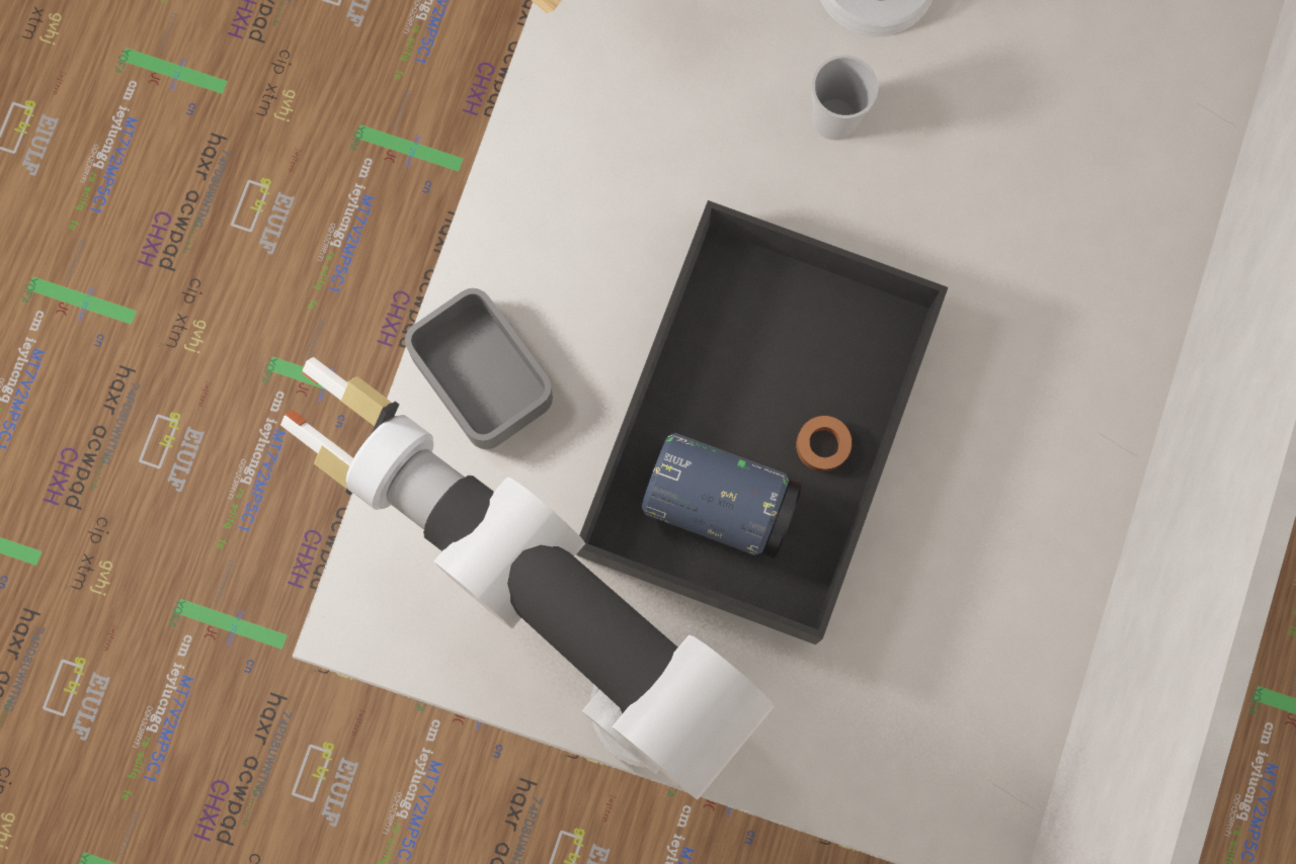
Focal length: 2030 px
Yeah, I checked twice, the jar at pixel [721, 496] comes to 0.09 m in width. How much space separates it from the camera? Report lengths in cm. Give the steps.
Actual size = 9.0 cm (as stated)
Endpoints: (706, 536), (736, 455)
Apparent size = √((736 − 706)² + (536 − 455)²) = 86 px
Distance = focal length × actual size / apparent size = 2030 × 9.0 / 86 = 212.4 cm
